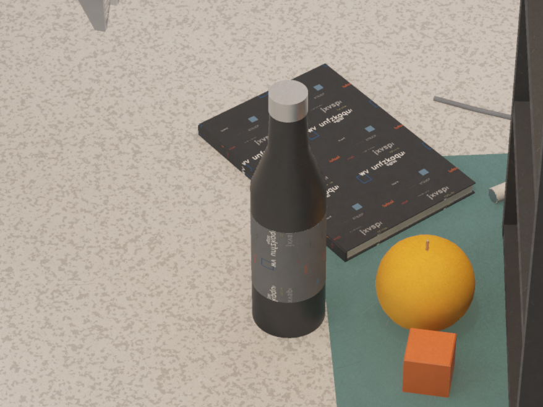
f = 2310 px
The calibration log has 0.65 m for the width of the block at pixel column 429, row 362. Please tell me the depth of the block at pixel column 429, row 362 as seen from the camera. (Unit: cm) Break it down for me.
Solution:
0.65 m can't be right, so I'll go by the picture.
Physical size ~ 3.9 cm
Endpoints: (403, 359), (454, 365)
Apparent size = sqrt((454 - 403)**2 + (365 - 359)**2) = 51 px
Distance = focal length * physical size / apparent size = 2310 * 3.9 / 51 = 176.6 cm
